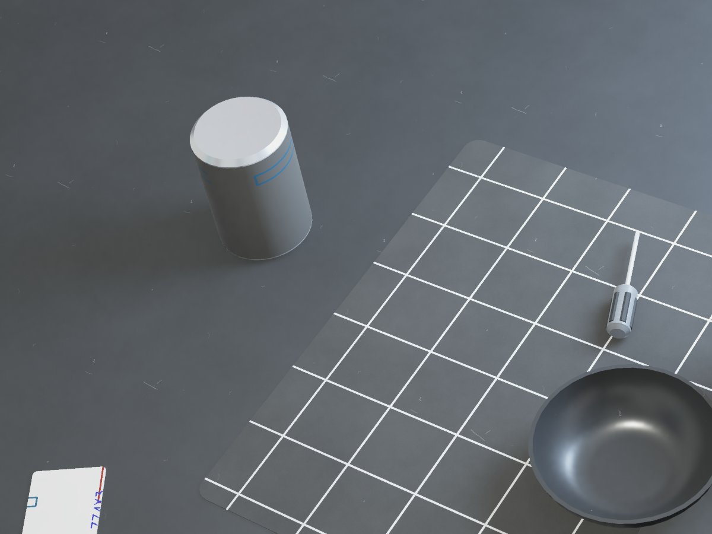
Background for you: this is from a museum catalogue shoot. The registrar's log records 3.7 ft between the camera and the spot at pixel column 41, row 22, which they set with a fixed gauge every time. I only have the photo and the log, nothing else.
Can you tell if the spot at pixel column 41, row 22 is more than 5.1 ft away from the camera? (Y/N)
N.
